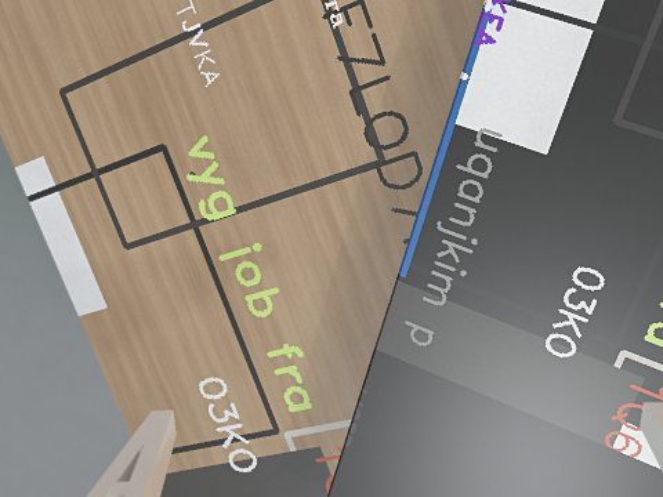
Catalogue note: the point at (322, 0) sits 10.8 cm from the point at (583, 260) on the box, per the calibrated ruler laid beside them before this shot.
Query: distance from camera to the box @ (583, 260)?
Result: About 21.8 cm.
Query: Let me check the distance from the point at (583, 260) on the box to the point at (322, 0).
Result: 10.8 cm.
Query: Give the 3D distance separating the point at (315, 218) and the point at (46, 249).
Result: About 102.5 cm.
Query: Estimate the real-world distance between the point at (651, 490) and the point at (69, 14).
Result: About 23.5 cm.
